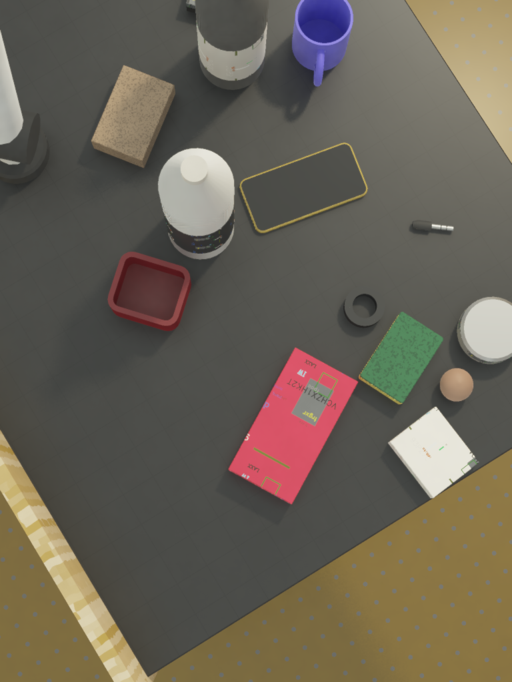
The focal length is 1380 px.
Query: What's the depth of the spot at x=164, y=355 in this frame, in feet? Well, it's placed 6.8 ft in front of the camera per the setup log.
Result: The spot at x=164, y=355 has a depth from the camera of 6.8 ft.
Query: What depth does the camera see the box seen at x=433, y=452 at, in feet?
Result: The distance between the lens and the box seen at x=433, y=452 is 6.7 ft.
